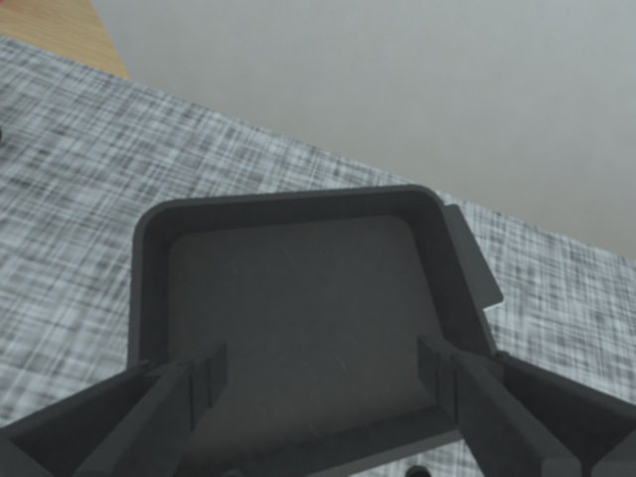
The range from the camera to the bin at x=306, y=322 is 282 mm.
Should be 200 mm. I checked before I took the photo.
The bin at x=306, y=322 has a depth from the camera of 200 mm.
